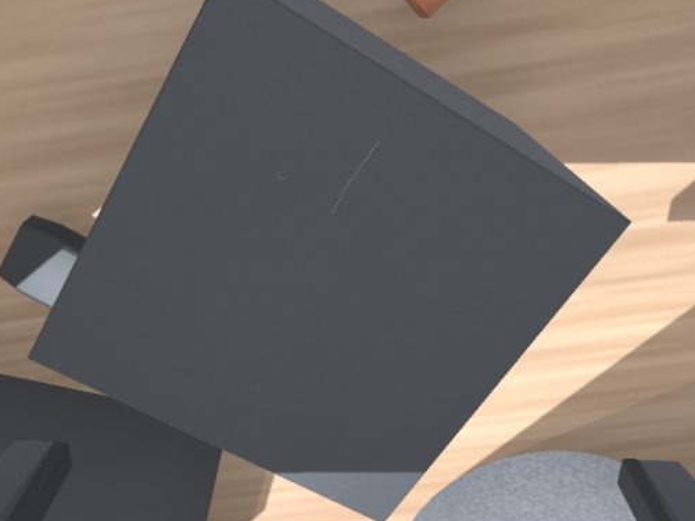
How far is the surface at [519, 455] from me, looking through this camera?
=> 0.169 m
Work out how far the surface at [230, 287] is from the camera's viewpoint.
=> 0.086 m
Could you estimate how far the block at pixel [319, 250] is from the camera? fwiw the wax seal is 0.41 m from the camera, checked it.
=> 0.084 m
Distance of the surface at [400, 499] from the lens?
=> 0.101 m
